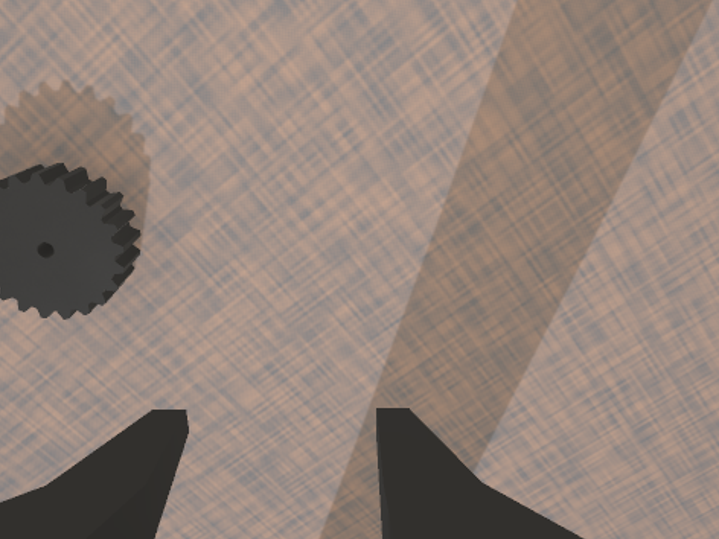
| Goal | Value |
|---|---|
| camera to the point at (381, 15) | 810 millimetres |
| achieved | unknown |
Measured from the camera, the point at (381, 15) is 183 millimetres away.
